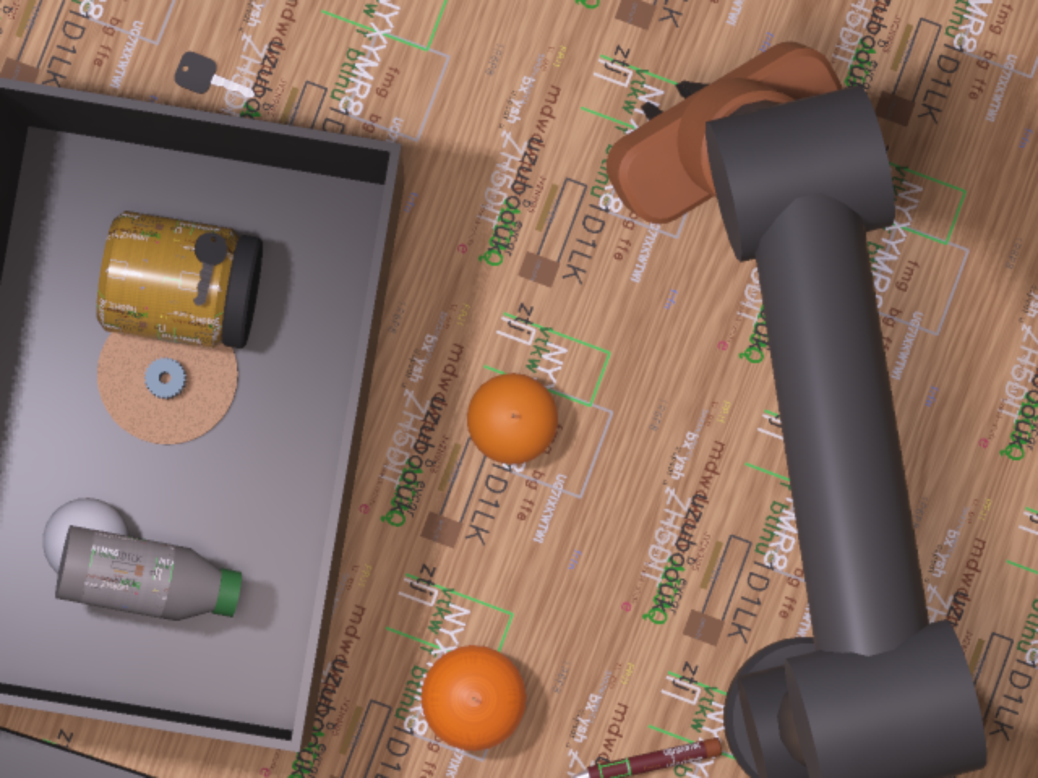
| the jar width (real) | 0.3ft |
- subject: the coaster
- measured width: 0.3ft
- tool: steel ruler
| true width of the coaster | 0.3ft |
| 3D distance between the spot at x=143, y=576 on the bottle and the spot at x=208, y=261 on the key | 0.7ft |
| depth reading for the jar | 7.1ft |
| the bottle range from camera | 7ft |
